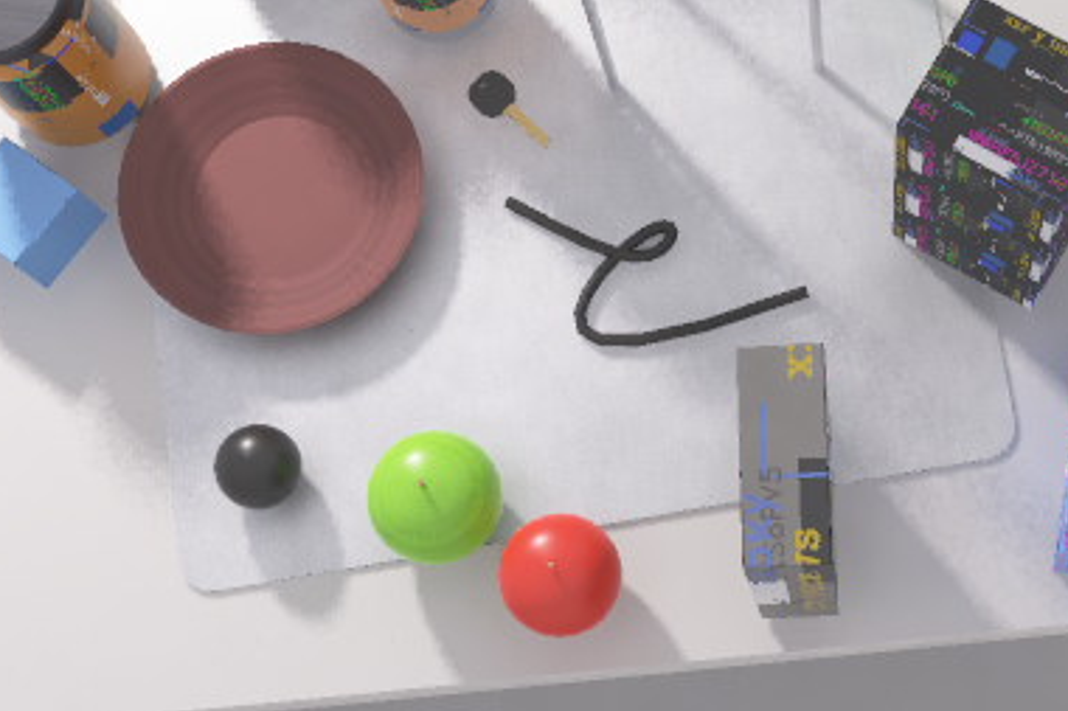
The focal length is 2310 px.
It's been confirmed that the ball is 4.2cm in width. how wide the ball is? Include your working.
Physical size = 4.2 cm, as given
Answer: 4.2 cm
